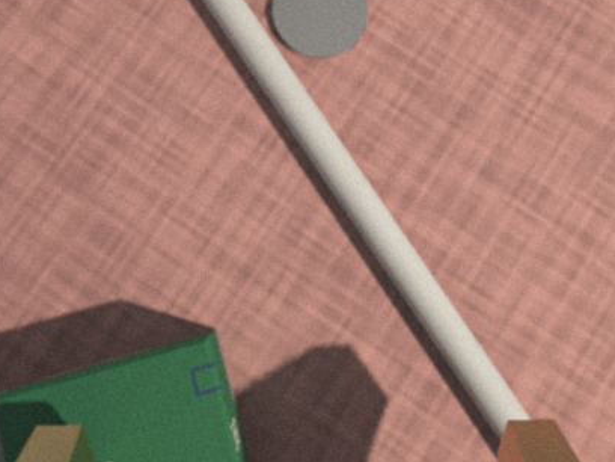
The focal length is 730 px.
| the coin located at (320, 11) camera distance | 151 mm. |
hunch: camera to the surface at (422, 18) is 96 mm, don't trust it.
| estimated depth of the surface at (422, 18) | 154 mm. |
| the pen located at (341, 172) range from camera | 143 mm. |
